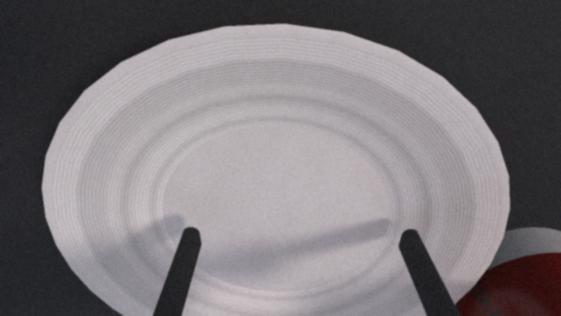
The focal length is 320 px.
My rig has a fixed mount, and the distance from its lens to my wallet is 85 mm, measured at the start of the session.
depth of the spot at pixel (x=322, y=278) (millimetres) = 174
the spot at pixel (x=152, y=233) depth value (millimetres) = 153
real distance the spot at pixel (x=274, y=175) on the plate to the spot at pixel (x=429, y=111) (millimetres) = 64
